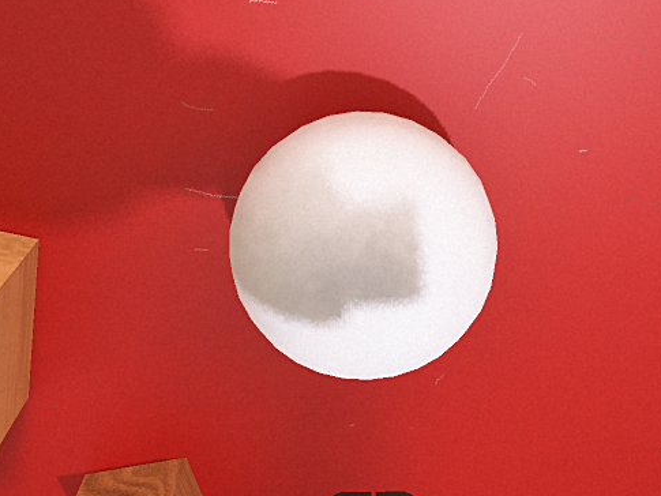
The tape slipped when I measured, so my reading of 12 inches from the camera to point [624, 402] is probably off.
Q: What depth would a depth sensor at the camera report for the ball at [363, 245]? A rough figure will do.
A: 7 inches.
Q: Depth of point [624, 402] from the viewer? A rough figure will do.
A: 10 inches.
